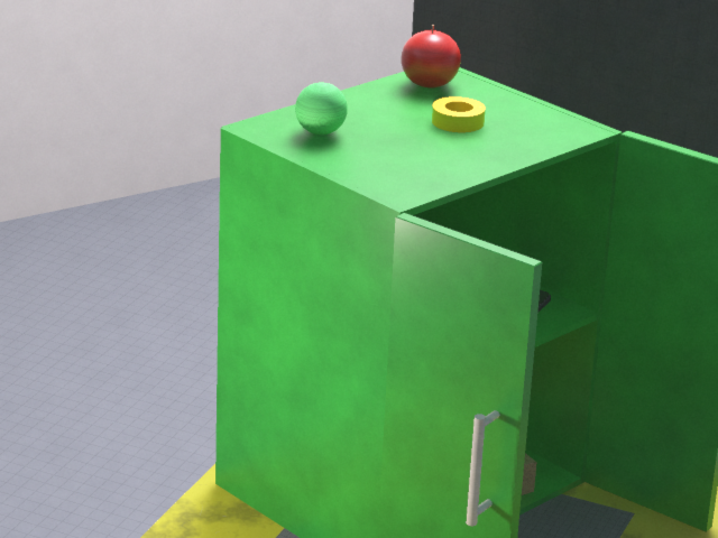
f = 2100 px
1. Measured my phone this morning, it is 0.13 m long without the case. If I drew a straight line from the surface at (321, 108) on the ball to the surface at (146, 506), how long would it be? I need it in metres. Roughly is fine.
~1.8 m.
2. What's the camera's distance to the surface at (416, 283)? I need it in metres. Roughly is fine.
~2.1 m.
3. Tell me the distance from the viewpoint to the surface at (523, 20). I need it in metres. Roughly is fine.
~2.8 m.
